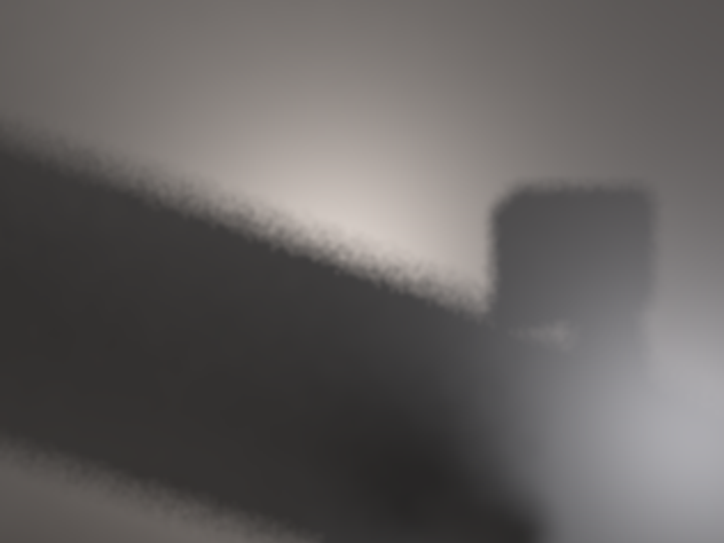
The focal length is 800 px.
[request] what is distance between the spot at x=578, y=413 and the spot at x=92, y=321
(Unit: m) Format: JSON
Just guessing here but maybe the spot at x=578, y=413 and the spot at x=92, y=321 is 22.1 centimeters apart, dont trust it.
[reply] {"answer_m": 0.113}
